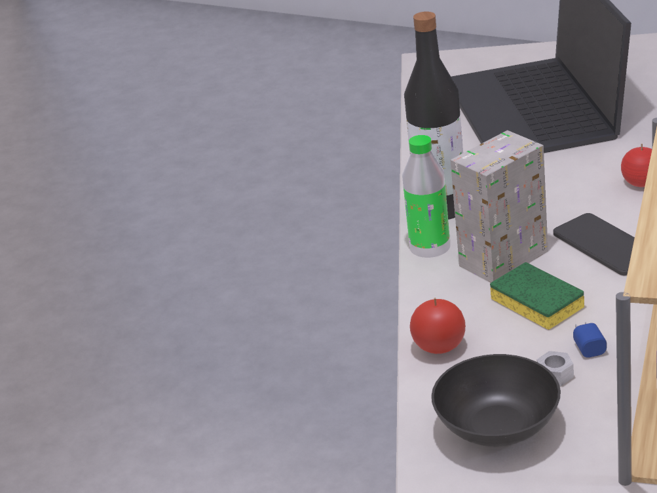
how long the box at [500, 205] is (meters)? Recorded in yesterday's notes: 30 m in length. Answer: Roughly 0.18 m. The 30 m figure must have the wrong number or unit.
